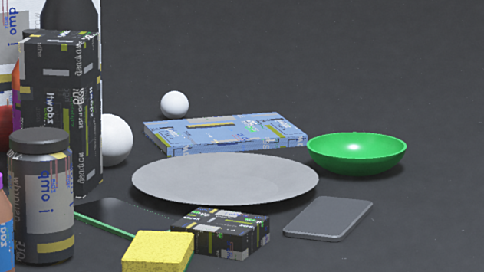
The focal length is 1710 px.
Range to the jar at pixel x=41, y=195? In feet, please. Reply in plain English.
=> The z-distance from the camera to the jar at pixel x=41, y=195 is 5.9 feet.
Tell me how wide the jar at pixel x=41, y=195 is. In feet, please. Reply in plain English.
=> In reality, the jar at pixel x=41, y=195 is 0.2 feet wide.
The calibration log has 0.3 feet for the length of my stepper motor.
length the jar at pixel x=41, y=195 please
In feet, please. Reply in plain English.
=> The true length of the jar at pixel x=41, y=195, not its pixel size, is 0.5 feet.
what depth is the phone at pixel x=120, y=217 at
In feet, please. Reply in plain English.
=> Seen from the camera, the phone at pixel x=120, y=217 lies at a depth of 6.4 feet.
